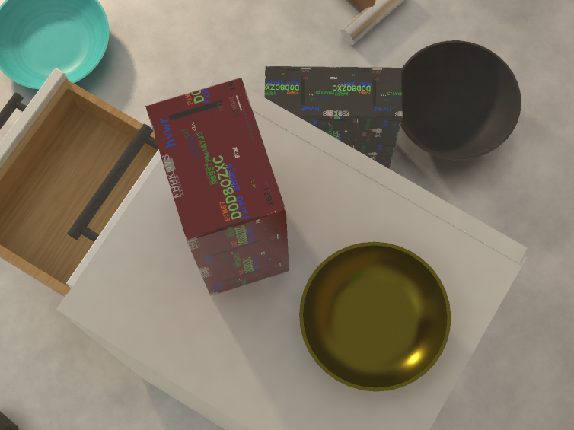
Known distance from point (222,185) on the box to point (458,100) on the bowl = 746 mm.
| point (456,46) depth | 1307 mm |
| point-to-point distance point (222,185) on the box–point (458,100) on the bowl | 746 mm |
